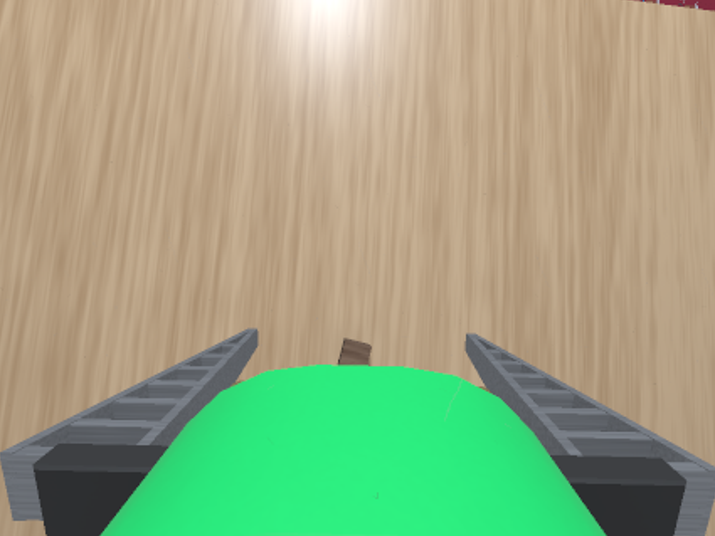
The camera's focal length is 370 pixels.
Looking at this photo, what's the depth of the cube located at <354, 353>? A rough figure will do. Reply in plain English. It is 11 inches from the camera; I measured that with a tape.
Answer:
It's 11 inches away.
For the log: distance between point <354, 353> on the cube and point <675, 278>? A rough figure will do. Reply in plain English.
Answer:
It comes to 12 inches.
